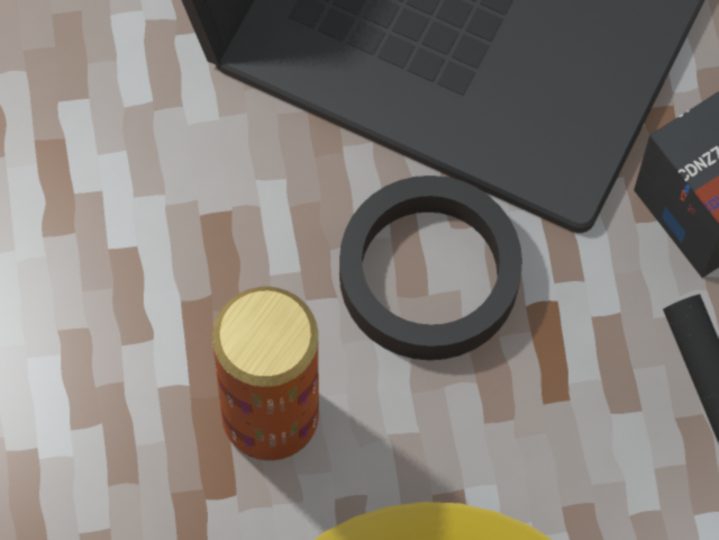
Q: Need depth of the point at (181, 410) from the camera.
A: 1.39m.
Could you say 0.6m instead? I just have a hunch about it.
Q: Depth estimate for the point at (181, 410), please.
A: 1.39m.
